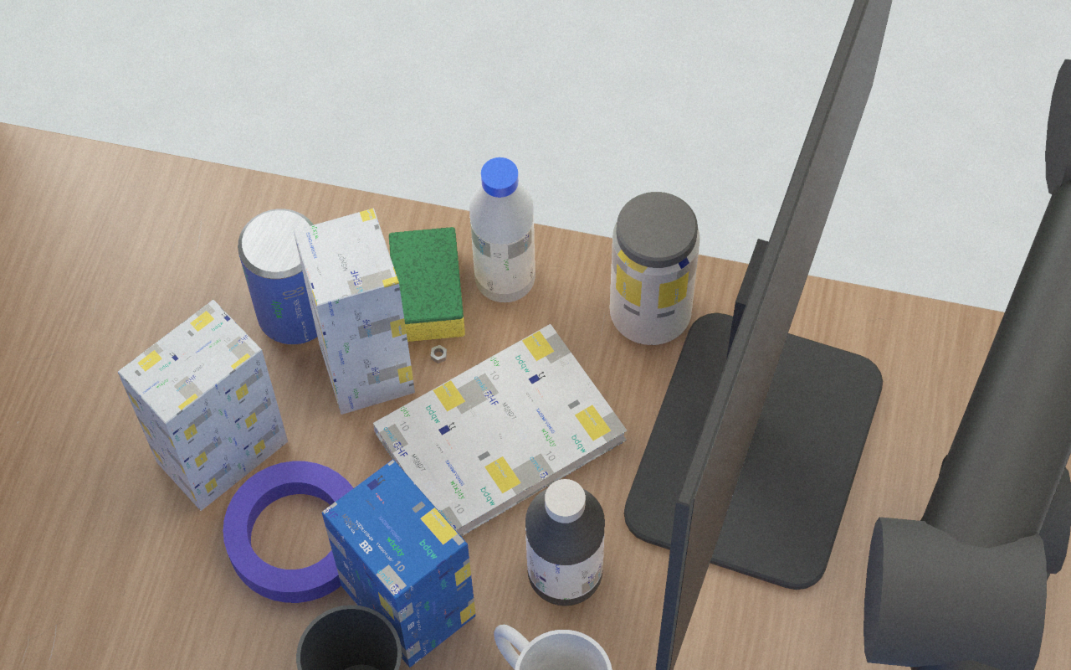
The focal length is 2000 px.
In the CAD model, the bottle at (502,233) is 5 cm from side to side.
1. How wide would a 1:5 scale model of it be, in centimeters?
1
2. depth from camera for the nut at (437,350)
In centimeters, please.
168
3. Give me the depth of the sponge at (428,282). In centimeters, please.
167
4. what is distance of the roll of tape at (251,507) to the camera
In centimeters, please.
159
